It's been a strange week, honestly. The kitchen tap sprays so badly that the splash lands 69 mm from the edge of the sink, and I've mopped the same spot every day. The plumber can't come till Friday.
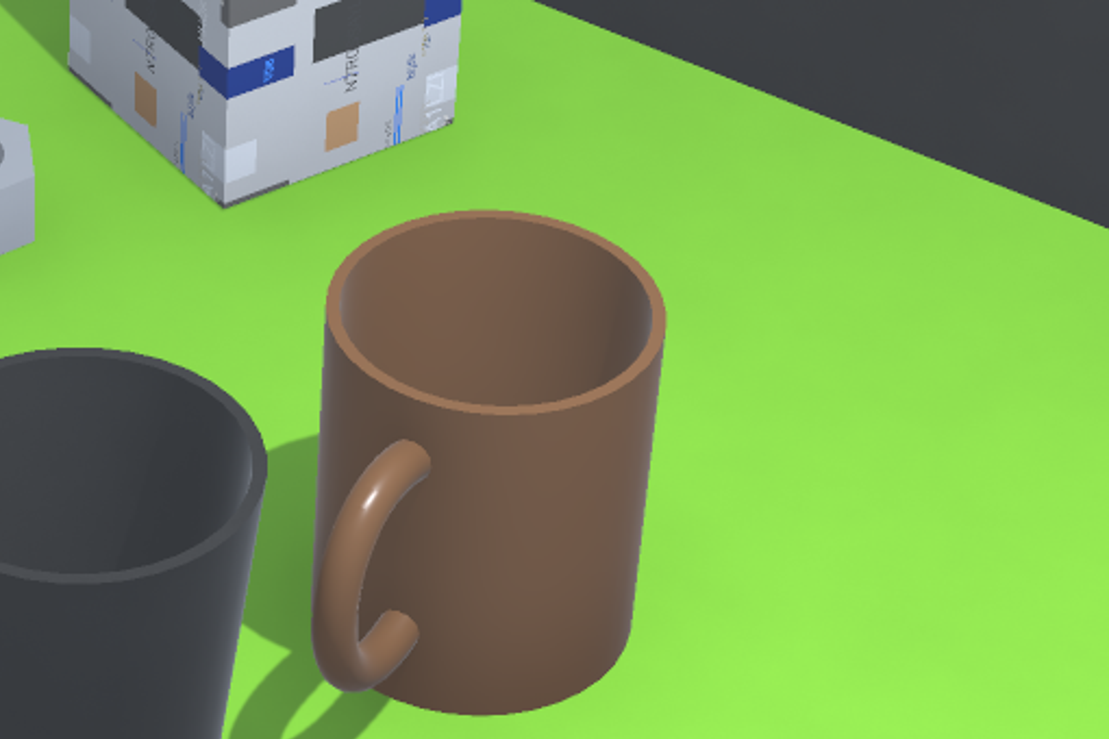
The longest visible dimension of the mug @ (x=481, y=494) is 113 mm.
